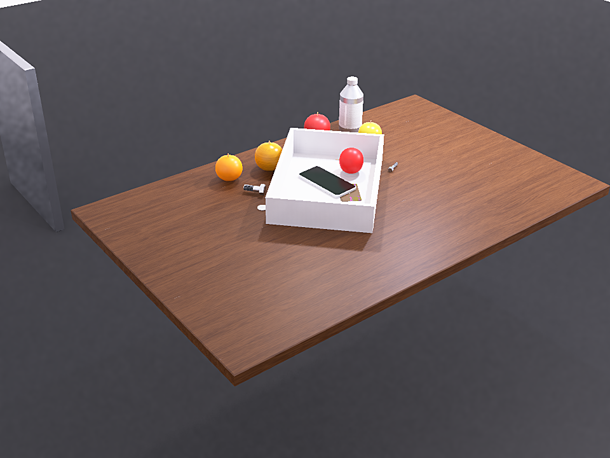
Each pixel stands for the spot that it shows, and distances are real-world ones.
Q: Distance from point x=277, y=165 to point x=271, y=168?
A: 0.3 feet.
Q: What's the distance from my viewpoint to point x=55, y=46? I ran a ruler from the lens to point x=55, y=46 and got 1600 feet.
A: Roughly 17.4 feet. The 1600 feet figure must have the wrong number or unit.
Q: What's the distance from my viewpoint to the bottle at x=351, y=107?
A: 7.6 feet.
